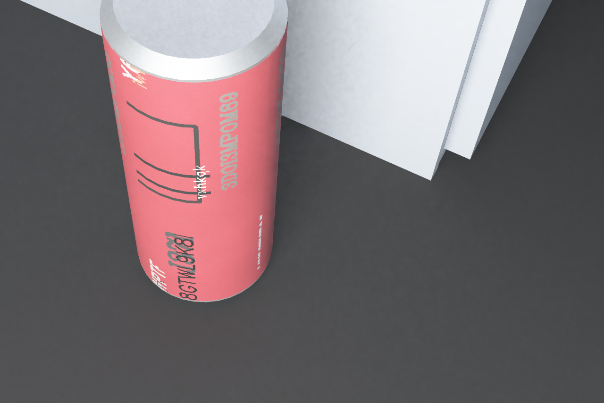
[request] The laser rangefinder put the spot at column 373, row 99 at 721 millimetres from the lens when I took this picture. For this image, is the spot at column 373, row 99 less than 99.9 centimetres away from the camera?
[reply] Yes.
